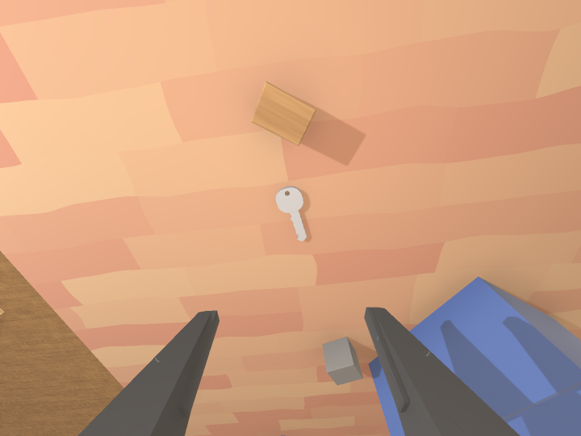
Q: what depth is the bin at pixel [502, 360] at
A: It's about 16.9 cm away.
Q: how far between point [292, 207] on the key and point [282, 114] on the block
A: approx 6.9 cm
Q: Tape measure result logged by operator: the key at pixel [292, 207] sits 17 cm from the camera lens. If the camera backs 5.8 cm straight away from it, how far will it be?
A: That comes to 22.8 cm.
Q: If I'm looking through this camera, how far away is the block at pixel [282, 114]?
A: Depth: 12.5 cm.
